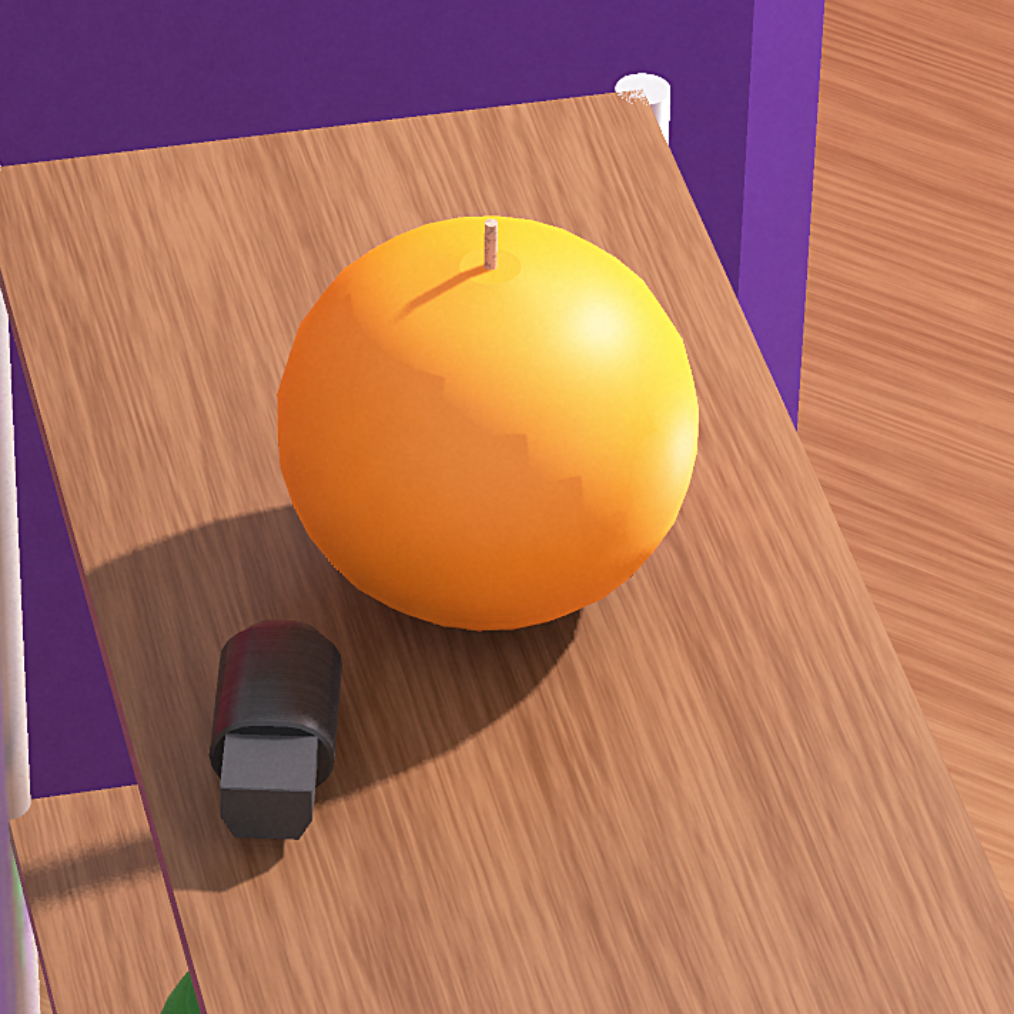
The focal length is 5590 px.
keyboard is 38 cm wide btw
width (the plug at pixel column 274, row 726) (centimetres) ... 2
